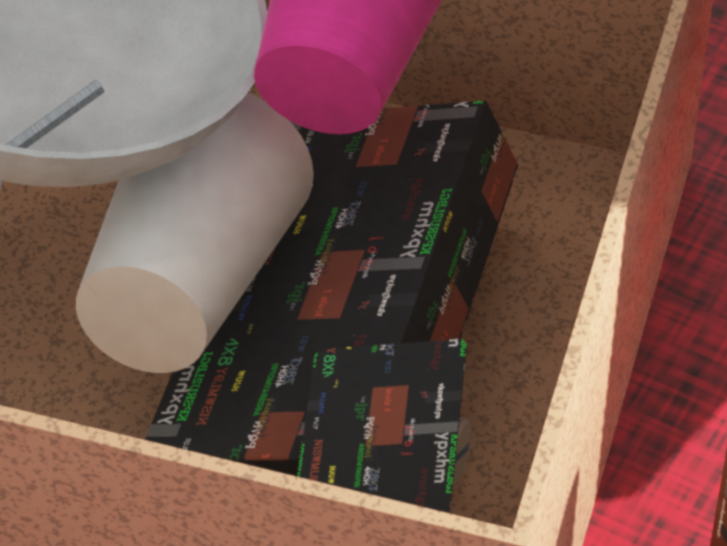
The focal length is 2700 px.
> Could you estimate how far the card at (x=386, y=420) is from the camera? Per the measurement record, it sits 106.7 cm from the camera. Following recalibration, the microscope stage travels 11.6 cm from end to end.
106.7 cm
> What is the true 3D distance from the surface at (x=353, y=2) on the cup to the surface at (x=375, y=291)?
13.2 cm
